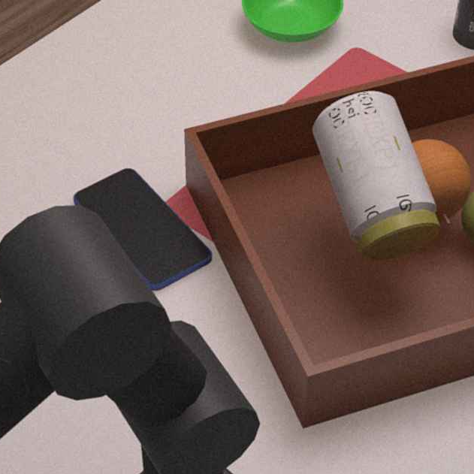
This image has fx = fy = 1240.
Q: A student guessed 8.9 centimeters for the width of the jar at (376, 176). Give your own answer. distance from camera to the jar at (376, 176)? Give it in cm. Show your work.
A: Physical size ≈ 7.5 cm
Edge pixels: (334, 191), (418, 159)
Apparent size = √((418 − 334)² + (191 − 159)²) = 90 px
Distance = focal length × physical size ÷ apparent size = 1240 × 7.5 ÷ 90 = 103.3 cm
